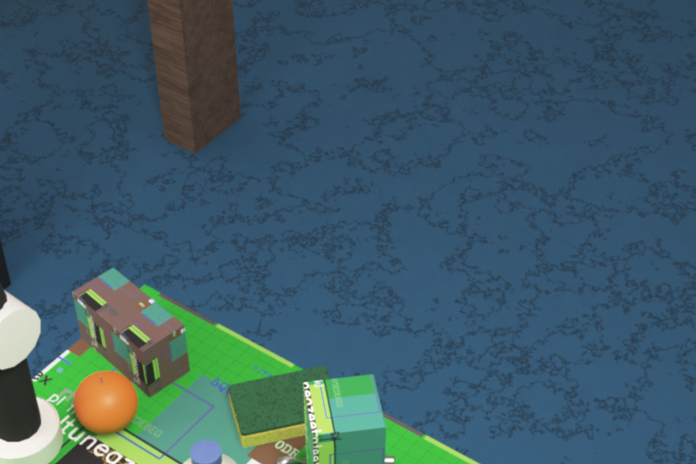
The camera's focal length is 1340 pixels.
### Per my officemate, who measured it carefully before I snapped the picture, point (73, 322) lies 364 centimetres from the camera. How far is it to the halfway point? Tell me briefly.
Going by the figure you gave, it's 182 centimetres.

